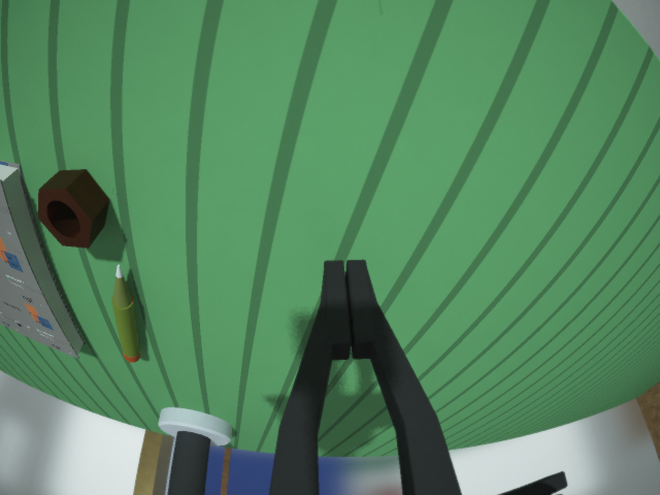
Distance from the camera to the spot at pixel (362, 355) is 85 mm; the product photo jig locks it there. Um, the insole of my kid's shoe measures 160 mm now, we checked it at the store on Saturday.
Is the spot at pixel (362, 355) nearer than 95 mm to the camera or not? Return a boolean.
true
